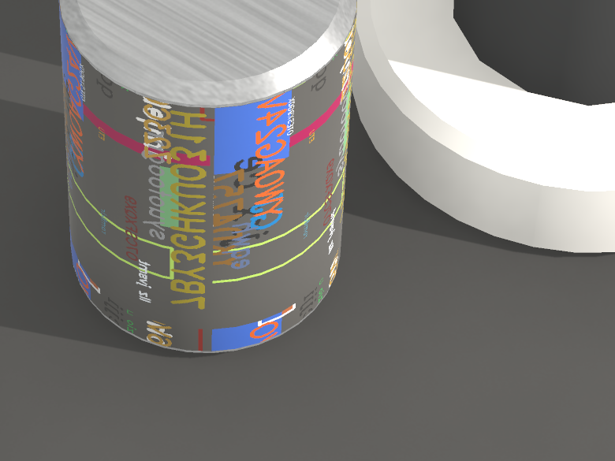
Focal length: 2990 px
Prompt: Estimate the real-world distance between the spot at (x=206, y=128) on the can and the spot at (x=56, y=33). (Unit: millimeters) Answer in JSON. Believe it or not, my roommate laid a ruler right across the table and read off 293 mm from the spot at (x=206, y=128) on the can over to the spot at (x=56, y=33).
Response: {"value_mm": 293}

